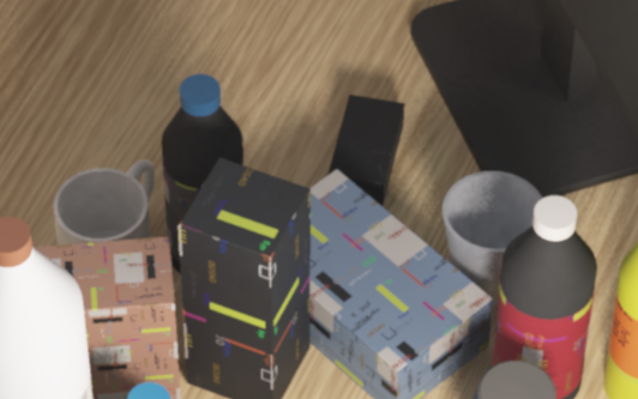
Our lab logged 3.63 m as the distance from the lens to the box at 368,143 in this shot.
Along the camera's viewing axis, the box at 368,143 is 3.63 m out.
